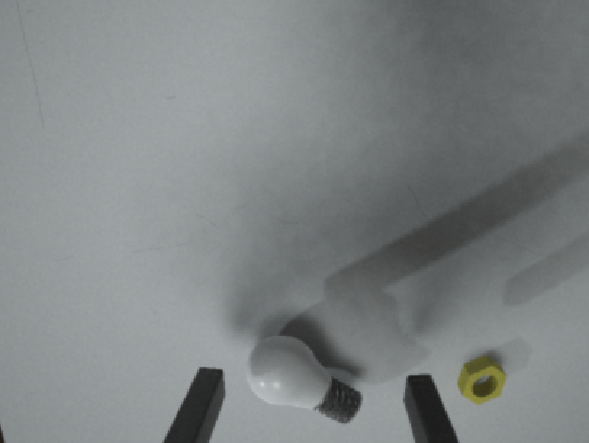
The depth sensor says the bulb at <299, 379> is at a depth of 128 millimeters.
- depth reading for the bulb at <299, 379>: 128 millimeters
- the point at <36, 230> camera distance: 148 millimeters
